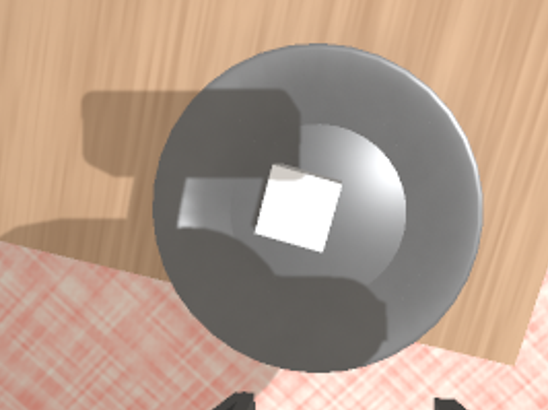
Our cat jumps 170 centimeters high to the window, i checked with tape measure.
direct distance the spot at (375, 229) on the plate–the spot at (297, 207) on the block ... 5.6 centimeters
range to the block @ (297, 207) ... 23.3 centimeters
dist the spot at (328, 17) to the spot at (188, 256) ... 15 centimeters
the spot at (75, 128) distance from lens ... 28.7 centimeters
